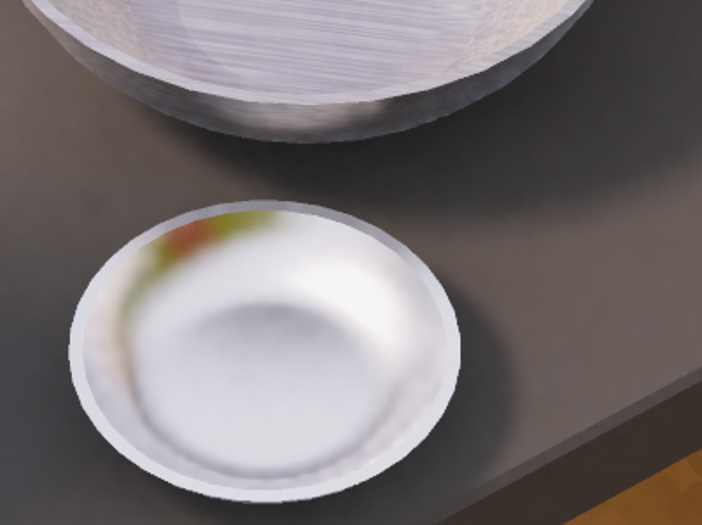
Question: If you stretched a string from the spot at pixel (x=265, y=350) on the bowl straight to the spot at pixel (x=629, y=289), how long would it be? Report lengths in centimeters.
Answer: 8.5

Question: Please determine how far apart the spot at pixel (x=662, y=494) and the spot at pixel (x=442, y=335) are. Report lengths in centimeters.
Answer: 83.4

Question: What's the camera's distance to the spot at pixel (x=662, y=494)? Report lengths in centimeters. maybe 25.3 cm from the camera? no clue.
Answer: 177.2

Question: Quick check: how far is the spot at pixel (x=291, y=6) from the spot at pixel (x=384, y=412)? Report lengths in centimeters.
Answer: 12.6

